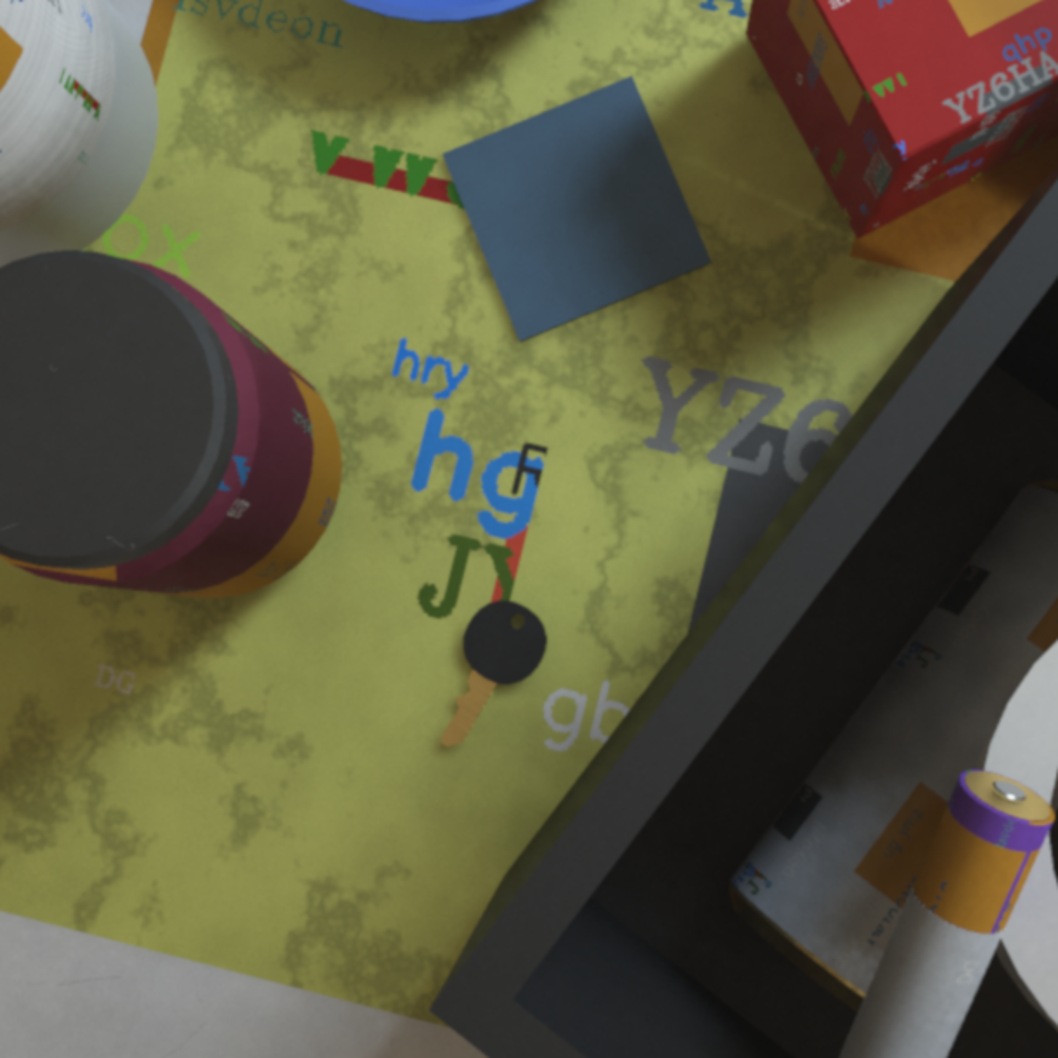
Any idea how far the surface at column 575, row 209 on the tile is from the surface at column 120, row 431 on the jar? 0.172 metres.
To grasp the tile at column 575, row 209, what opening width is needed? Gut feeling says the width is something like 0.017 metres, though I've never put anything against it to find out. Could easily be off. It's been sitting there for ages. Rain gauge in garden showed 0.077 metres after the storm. 0.056 metres.
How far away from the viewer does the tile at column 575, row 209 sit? 0.475 metres.
